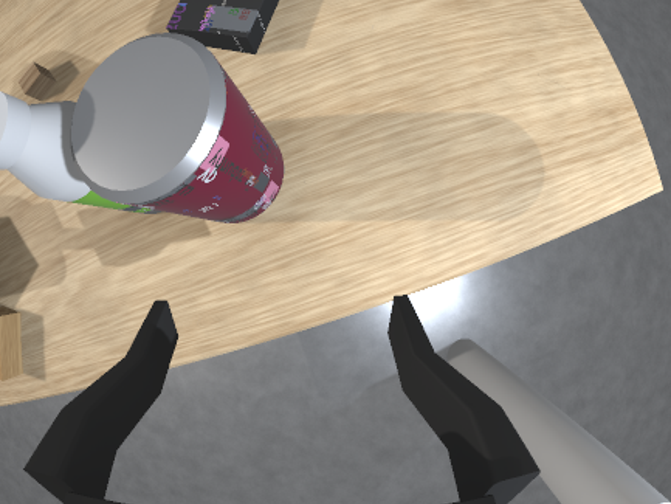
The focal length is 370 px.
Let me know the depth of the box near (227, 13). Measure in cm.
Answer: 20.3
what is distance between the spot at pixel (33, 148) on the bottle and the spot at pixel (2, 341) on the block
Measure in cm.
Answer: 22.3
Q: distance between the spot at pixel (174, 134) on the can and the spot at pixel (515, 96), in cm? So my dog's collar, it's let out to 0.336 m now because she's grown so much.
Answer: 22.2
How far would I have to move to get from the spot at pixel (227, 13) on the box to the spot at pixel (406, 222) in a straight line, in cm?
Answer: 18
